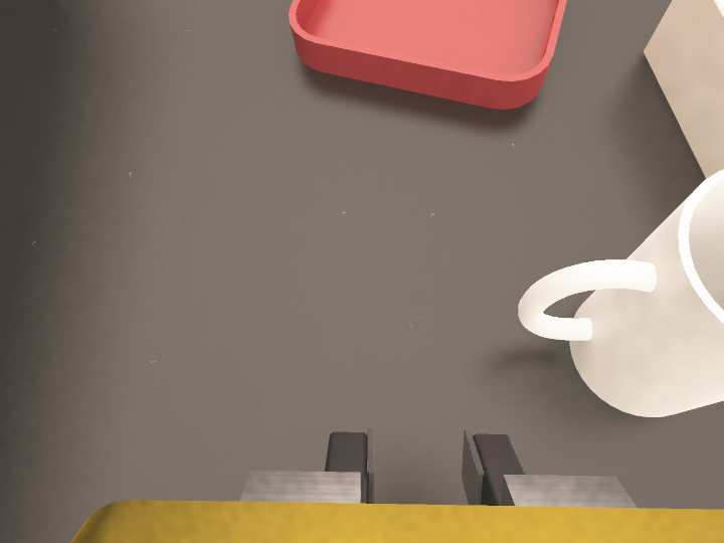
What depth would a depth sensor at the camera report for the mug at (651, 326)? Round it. The camera is 0.19 meters from the mug at (651, 326).
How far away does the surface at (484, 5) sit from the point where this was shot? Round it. 0.35 meters.
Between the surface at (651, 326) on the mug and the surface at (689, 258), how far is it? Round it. That's roughly 0.03 meters.
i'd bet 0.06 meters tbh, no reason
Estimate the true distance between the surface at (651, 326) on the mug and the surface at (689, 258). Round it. Approximately 0.03 meters.
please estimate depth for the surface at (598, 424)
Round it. It's 0.25 meters away.
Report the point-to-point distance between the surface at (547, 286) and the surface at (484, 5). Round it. My estimate is 0.24 meters.
